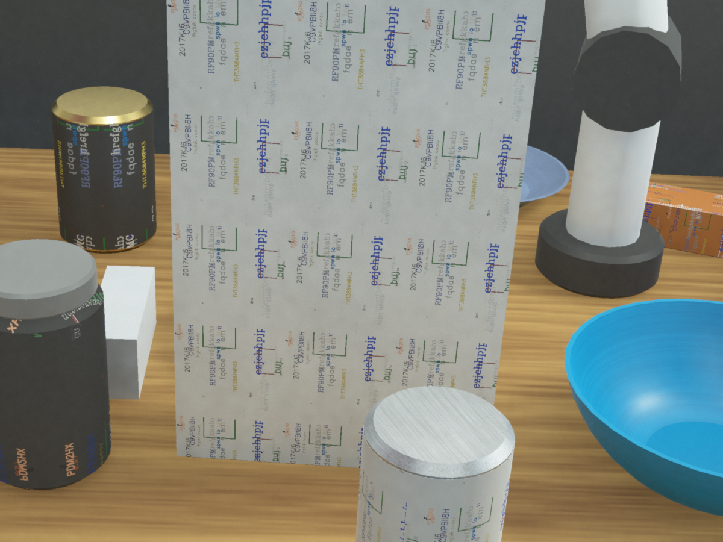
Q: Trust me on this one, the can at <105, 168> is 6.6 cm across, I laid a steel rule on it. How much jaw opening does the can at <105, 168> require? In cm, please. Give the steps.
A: Real size ~ 6.6 cm (your figure)
So the width is 6.6 cm.
